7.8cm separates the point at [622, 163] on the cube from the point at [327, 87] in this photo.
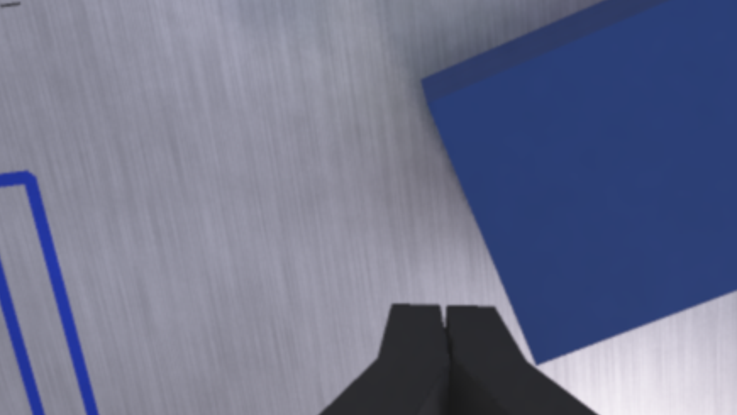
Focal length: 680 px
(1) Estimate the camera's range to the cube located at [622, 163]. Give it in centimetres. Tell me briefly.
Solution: 11.5cm.
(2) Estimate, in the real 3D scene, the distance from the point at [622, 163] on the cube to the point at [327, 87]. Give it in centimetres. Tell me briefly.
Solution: 7.8cm
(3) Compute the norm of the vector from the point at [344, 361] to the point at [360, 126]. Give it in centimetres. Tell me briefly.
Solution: Straight line: 6.5cm.
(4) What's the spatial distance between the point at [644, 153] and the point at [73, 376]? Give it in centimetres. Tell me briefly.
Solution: 16cm
